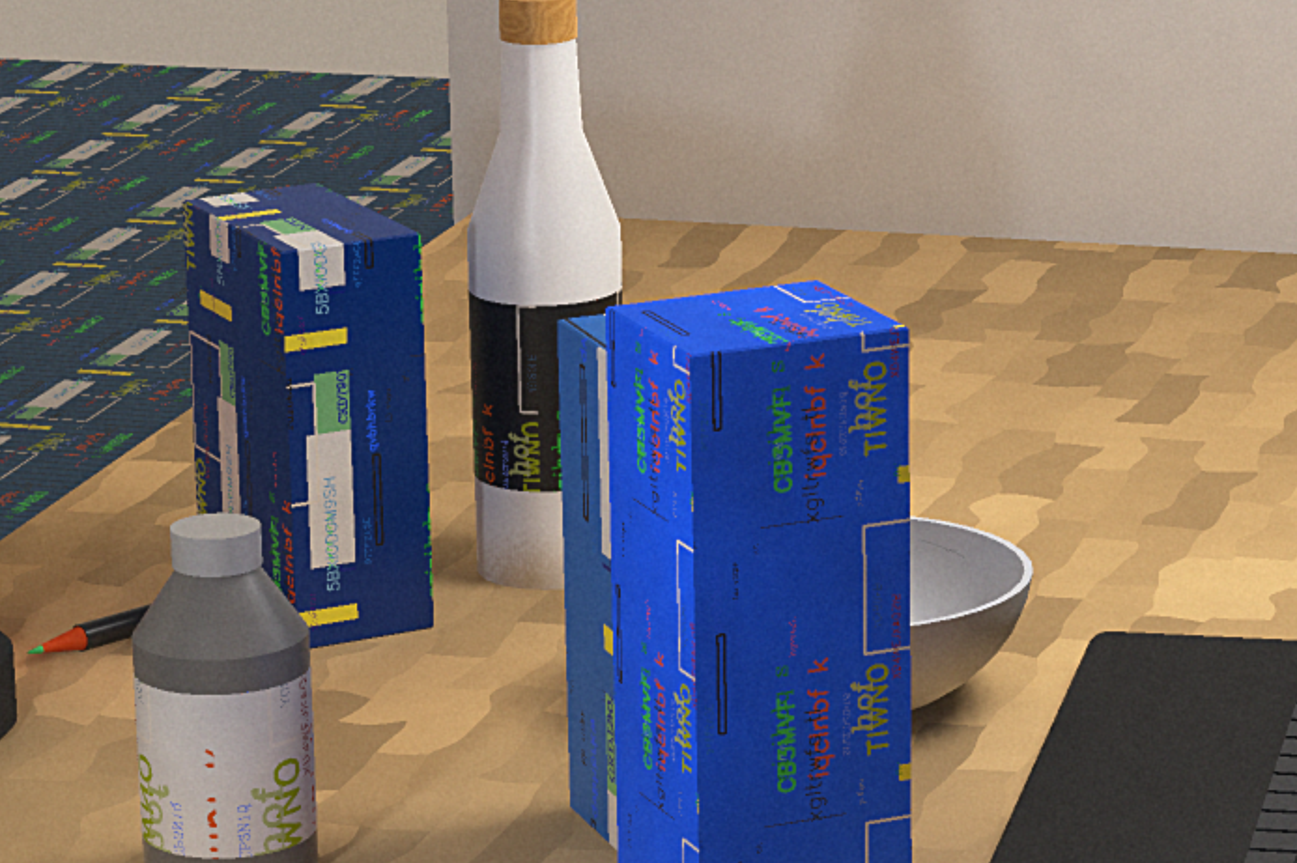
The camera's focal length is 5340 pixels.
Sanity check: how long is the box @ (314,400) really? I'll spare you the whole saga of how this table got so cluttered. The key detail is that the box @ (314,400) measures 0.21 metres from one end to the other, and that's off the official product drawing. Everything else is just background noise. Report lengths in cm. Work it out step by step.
Actual size = 21.0 cm (your figure)
No estimate is needed, so the answer is 21.0 cm.
